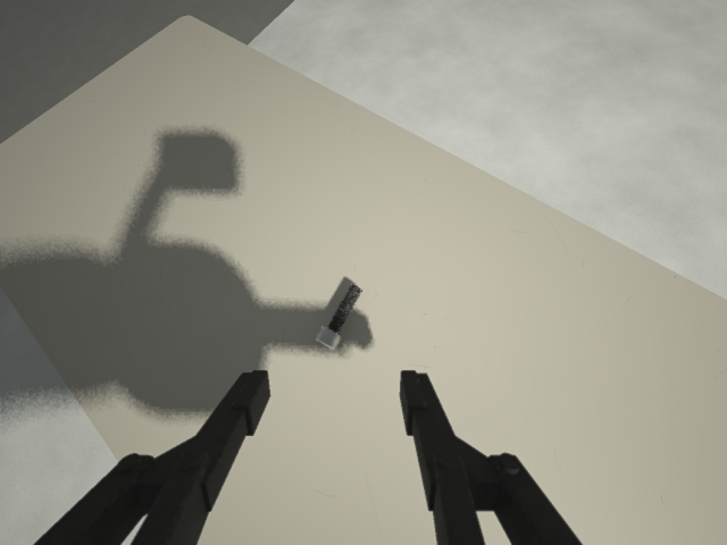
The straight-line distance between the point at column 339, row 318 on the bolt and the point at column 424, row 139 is 13.7 cm.
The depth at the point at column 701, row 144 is 17.6 cm.
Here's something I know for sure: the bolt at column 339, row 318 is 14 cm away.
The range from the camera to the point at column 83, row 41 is 165.3 cm.
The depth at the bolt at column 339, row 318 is 14 cm.
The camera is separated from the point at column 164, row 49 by 24.5 cm.
